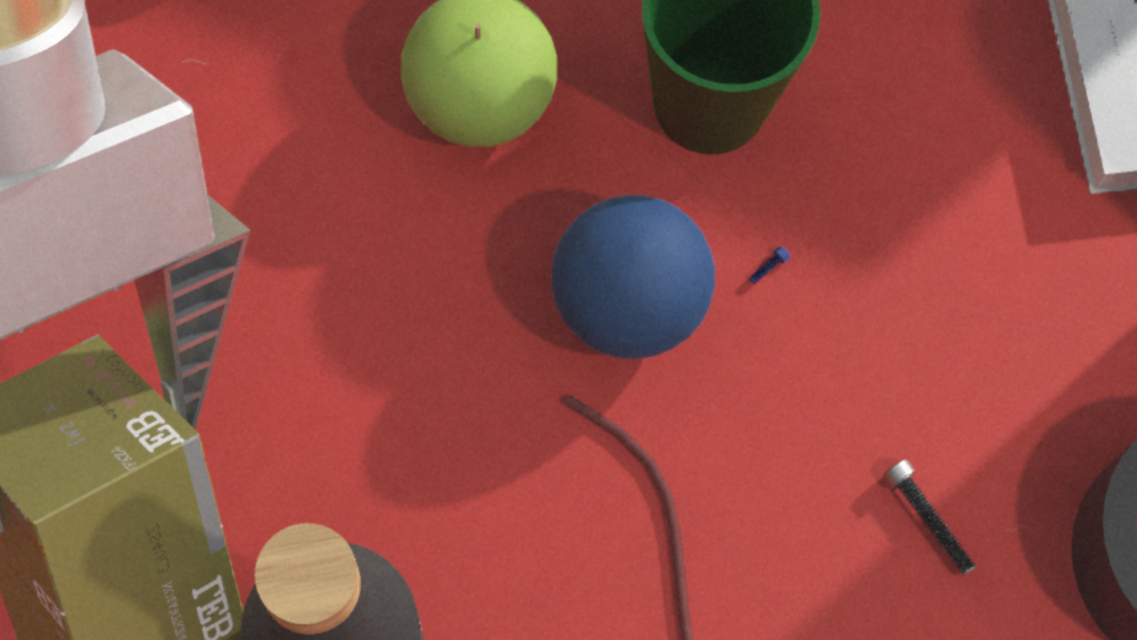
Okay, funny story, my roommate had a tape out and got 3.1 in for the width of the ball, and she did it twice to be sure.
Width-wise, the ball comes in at 3.1 in.
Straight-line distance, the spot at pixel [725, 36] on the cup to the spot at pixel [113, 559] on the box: 17.5 in.
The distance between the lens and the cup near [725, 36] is 44 in.
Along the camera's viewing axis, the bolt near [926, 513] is 41.2 in out.
